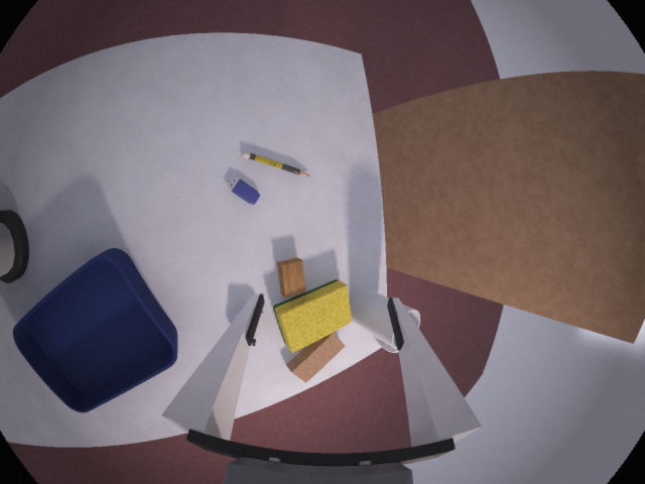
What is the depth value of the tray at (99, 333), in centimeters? 17.8 cm
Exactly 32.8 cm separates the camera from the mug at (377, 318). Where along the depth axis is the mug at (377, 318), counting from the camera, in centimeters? 32.8 cm
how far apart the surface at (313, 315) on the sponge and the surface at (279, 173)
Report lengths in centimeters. 19.5 cm
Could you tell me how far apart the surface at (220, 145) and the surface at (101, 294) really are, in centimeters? 23.2 cm
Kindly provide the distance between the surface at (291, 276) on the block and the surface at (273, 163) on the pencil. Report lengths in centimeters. 14.5 cm
